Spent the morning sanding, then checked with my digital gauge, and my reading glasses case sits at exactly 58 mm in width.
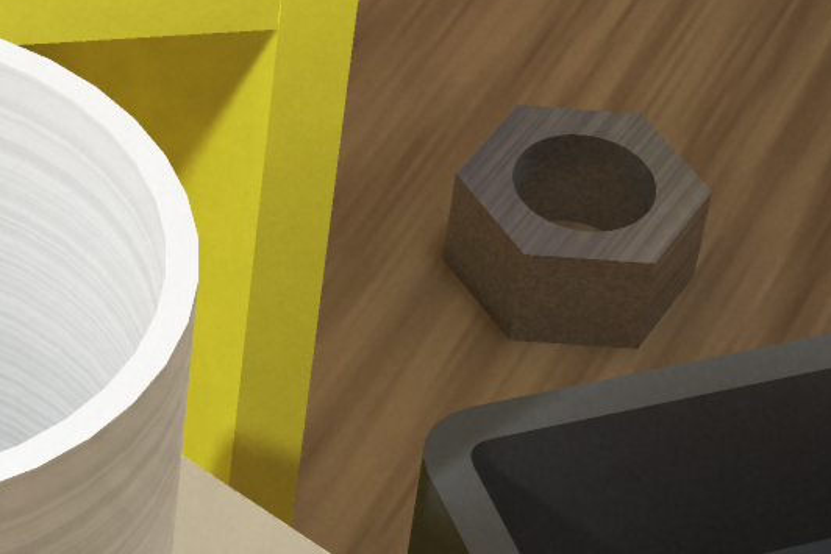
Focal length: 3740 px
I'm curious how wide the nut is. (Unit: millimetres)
44 mm
